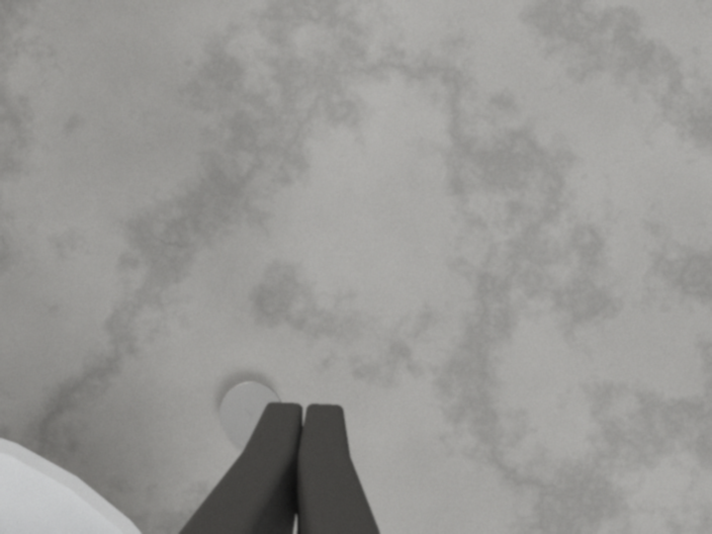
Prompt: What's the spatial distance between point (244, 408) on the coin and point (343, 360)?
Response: 3.1 cm

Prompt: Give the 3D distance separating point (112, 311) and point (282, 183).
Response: 6.2 cm

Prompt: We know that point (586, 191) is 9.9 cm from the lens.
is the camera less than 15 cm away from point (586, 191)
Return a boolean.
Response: true

